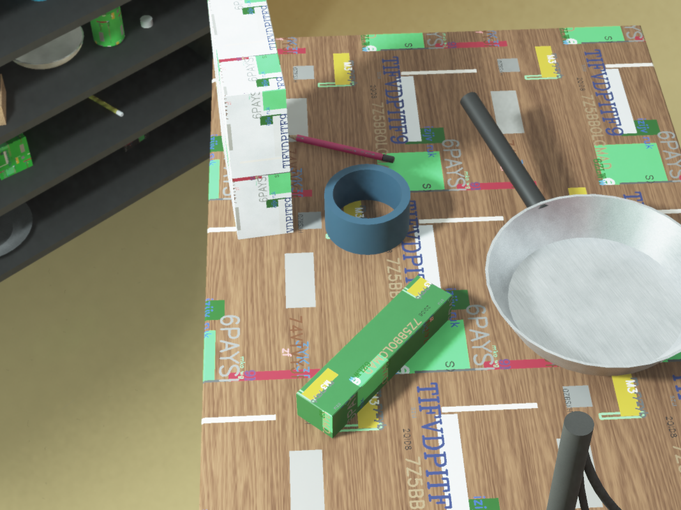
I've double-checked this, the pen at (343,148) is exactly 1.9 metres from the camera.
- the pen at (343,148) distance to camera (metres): 1.9
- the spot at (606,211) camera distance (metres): 1.77
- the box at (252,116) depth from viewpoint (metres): 1.63
